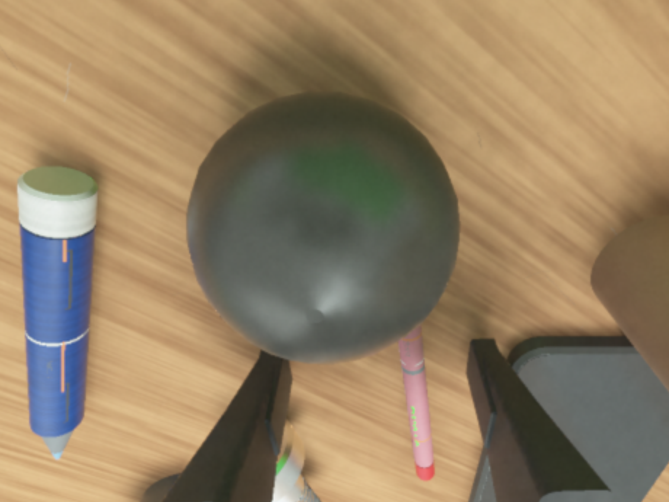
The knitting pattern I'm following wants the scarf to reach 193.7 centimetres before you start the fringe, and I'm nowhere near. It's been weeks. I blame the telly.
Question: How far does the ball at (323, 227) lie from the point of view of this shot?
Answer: I'd say 5.9 centimetres.

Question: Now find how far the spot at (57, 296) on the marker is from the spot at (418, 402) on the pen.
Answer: Estimated: 11.4 centimetres.

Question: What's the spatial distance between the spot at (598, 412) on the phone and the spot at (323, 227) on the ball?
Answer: They're about 14.1 centimetres apart.

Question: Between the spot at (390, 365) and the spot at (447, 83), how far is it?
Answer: It comes to 9.5 centimetres.

